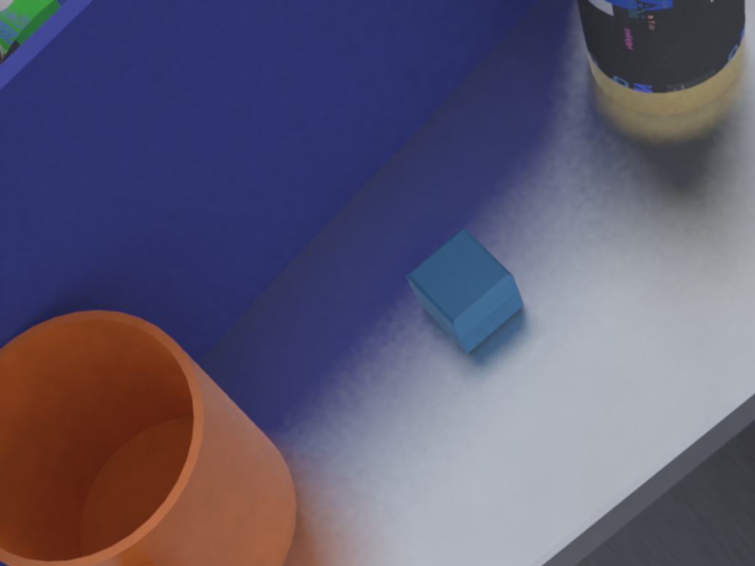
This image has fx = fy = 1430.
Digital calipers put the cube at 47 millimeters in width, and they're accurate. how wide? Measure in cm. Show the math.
Physical span = 4.7 cm (given)
No estimate is needed, so the answer is 4.7 cm.
